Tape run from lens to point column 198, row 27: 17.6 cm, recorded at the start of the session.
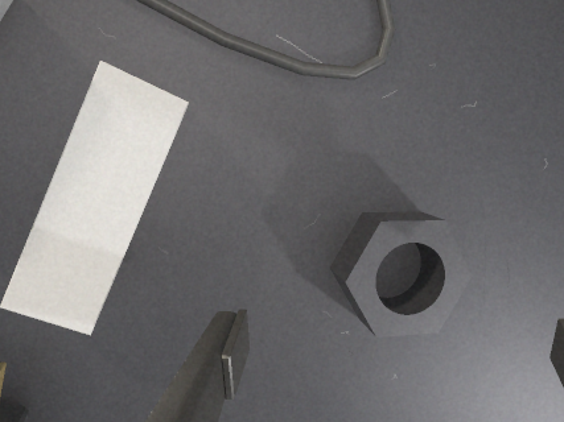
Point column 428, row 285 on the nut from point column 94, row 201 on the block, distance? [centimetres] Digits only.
10.9
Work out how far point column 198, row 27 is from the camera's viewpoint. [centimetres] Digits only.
17.6
